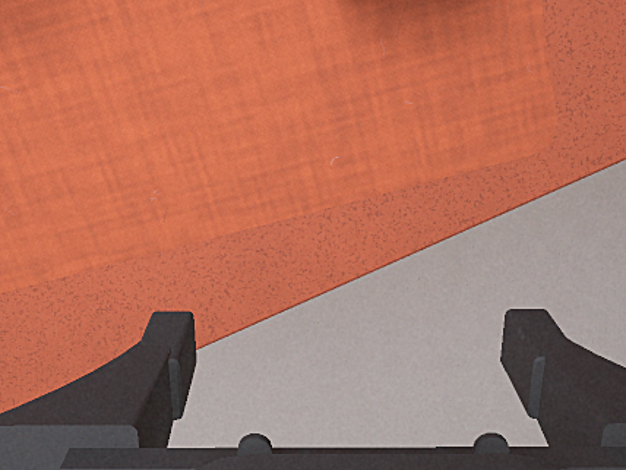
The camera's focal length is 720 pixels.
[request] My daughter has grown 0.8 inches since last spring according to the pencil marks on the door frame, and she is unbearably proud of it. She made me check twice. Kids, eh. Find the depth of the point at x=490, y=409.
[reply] 46.7 inches
